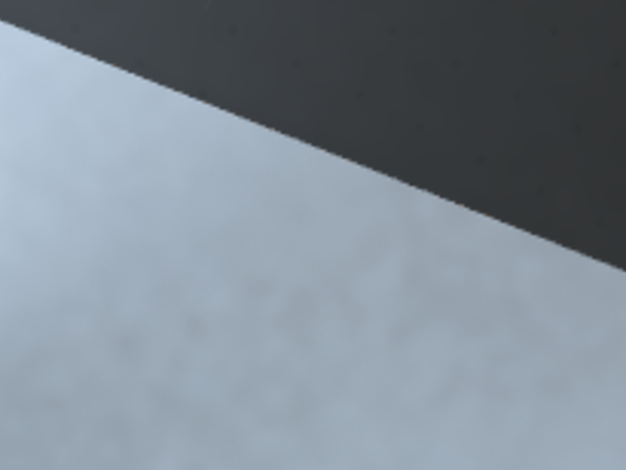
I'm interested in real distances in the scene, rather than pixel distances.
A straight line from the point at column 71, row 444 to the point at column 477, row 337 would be 15.5 centimetres long.
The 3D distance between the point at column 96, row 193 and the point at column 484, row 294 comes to 13.9 centimetres.
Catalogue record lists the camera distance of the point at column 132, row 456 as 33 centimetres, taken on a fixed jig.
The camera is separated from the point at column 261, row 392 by 32.3 centimetres.
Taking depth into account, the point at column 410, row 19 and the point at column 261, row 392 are 15 centimetres apart.
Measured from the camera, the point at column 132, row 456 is 33 centimetres away.
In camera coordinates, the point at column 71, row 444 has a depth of 32.9 centimetres.
